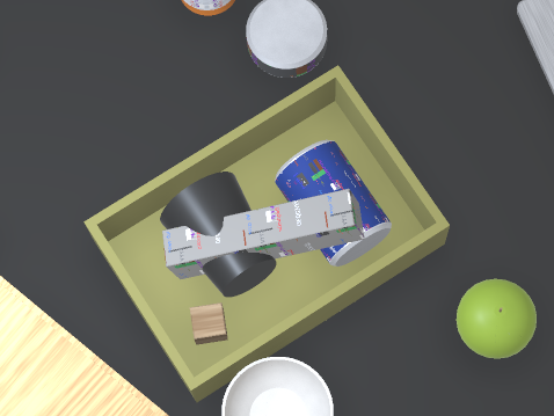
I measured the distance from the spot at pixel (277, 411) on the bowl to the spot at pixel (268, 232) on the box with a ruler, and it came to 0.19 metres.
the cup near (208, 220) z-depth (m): 1.64
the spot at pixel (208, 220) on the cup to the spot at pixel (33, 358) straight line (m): 0.3
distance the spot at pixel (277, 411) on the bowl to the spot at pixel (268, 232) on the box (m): 0.19
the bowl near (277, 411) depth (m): 1.68
